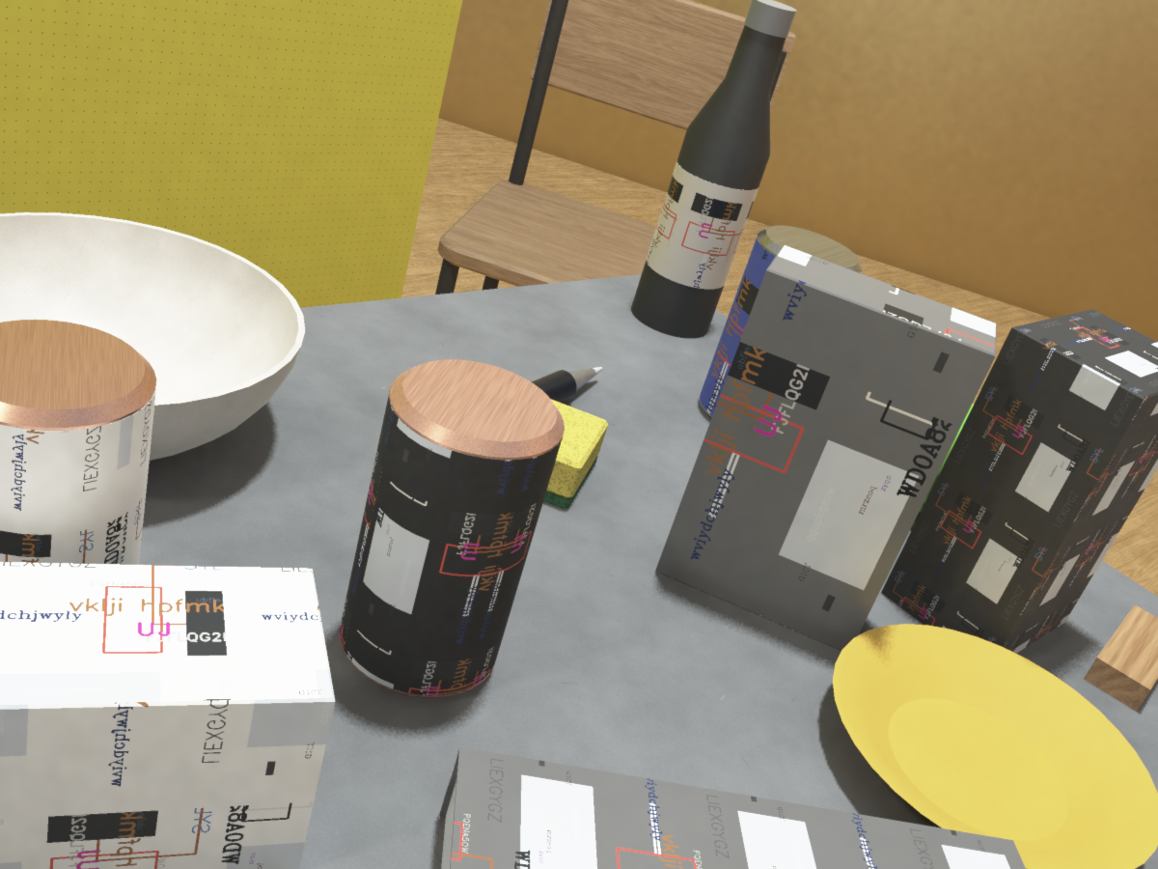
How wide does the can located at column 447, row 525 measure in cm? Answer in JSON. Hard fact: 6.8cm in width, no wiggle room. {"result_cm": 6.8}
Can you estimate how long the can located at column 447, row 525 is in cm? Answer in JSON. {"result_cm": 14.3}
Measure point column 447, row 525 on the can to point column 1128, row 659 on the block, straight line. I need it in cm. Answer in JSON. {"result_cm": 41.6}
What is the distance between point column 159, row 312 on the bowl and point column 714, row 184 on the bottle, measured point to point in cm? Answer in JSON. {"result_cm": 40}
